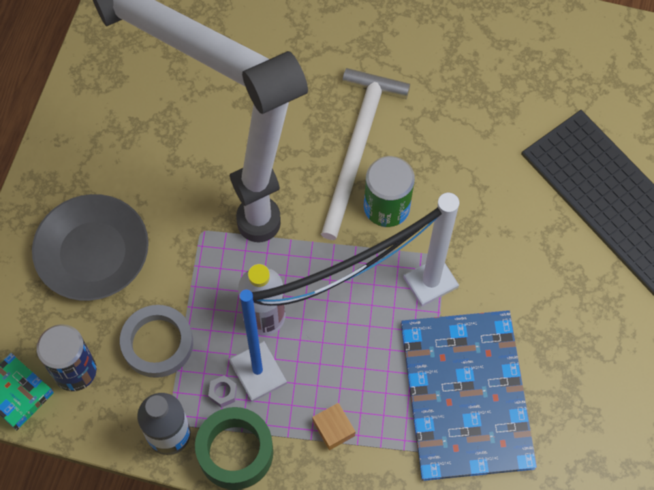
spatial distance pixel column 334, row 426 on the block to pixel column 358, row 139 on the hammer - 0.48 m
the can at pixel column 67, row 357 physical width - 0.06 m
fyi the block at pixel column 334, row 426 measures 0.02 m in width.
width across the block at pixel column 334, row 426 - 0.02 m
